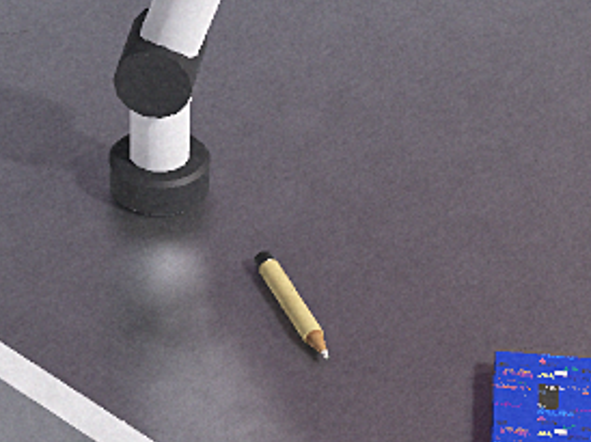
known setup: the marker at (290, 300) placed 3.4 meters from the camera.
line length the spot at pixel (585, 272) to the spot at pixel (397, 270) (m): 0.21
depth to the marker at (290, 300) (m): 3.4
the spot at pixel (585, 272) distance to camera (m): 3.5
